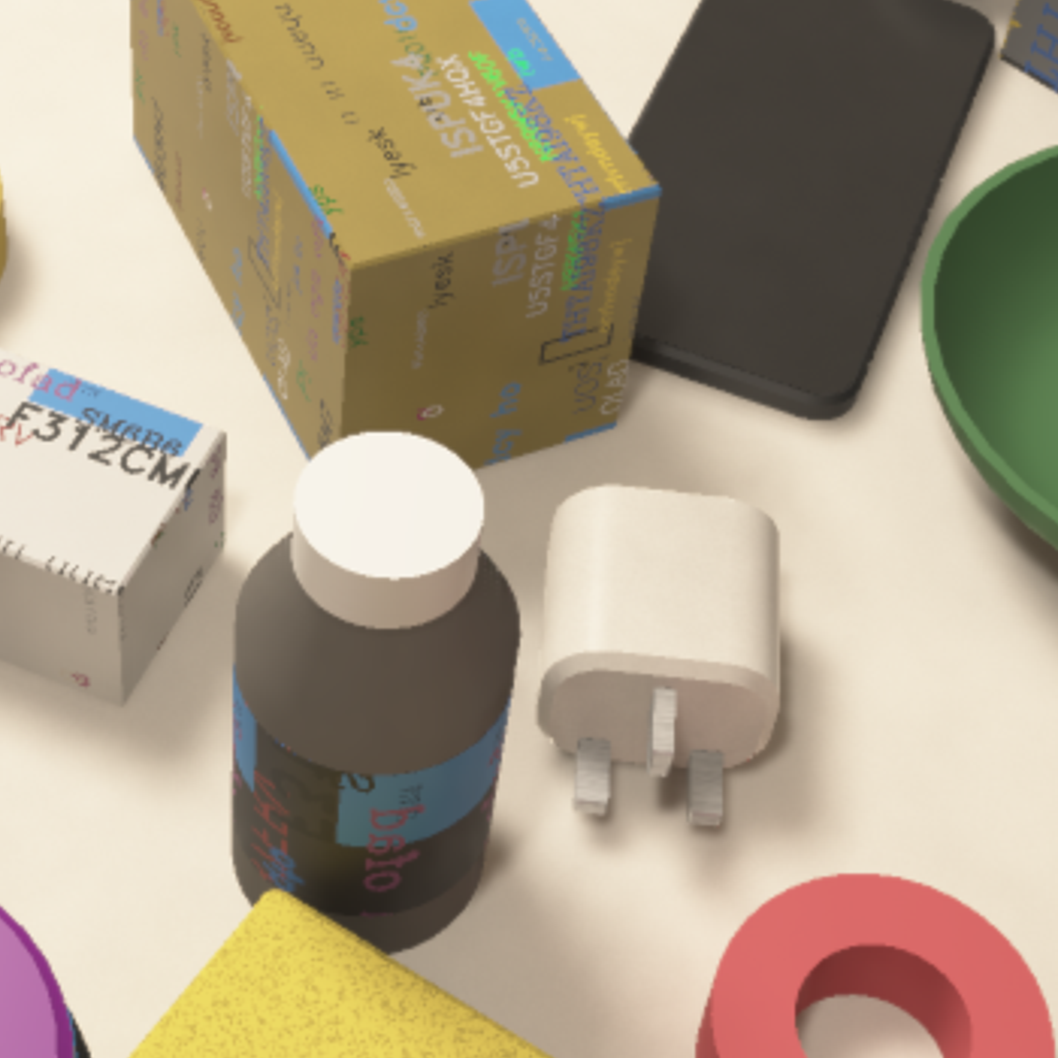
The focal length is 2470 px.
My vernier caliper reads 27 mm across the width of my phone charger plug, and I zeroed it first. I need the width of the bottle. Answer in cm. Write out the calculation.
Distance from the camera ≈ 40.7 cm
Endpoints: (233, 668), (507, 711)
Size in pixels = √((507 - 233)² + (711 - 668)²) = 277 px
Physical size = distance from the camera · size in pixels / focal length = 40.7 · 277 / 2470 = 4.6 cm
